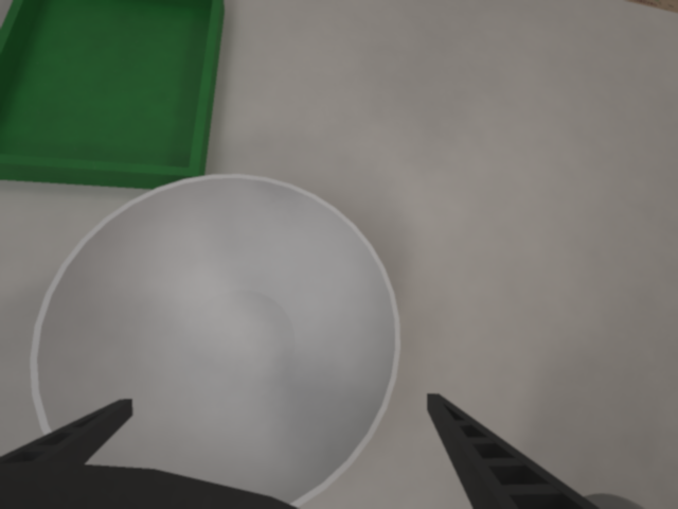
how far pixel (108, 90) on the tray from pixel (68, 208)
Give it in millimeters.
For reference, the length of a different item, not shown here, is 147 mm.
Straight line: 114 mm.

